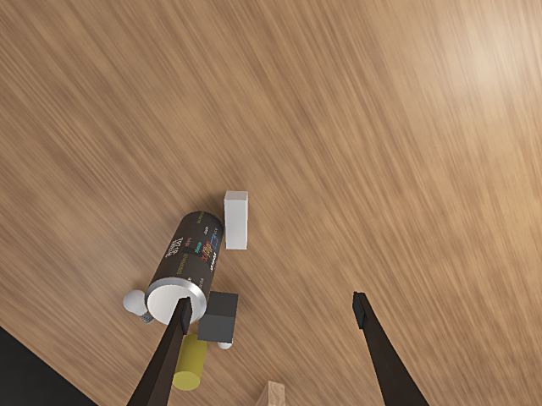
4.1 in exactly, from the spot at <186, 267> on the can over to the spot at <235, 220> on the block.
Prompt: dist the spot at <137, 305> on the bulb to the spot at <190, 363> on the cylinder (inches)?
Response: 4.4 in

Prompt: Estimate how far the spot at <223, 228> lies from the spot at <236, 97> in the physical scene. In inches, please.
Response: 6.6 in

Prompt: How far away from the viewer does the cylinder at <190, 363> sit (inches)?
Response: 18.9 in

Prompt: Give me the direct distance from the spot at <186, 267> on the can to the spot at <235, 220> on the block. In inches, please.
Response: 4.1 in

